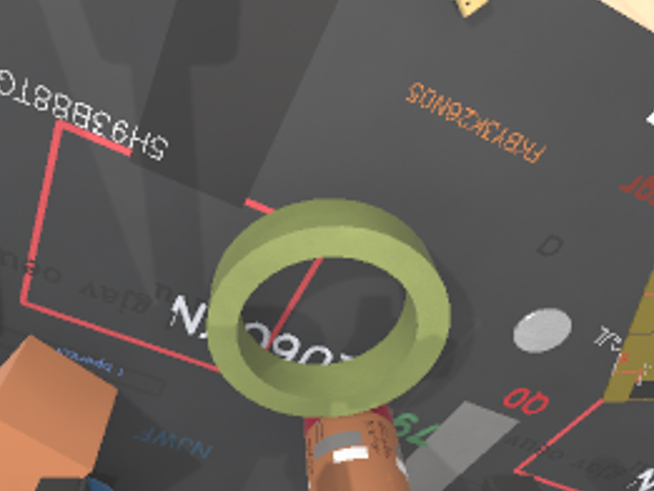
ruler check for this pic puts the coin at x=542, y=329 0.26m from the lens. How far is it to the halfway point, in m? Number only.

0.13

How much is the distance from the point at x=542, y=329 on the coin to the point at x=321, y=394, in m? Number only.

0.1

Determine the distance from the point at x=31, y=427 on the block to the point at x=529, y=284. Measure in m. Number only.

0.23

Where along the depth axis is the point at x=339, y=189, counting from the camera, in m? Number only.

0.22

